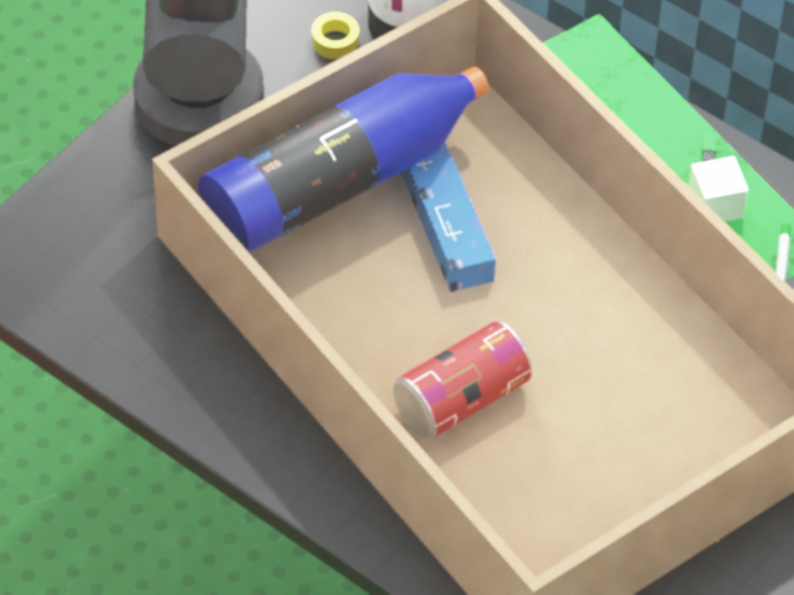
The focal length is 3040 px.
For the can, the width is 0.07 meters.
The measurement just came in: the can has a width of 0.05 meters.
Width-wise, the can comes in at 0.05 meters.
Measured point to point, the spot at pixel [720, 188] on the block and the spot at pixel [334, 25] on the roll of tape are 0.35 meters apart.
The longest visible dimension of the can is 0.1 meters.
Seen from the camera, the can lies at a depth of 2.18 meters.
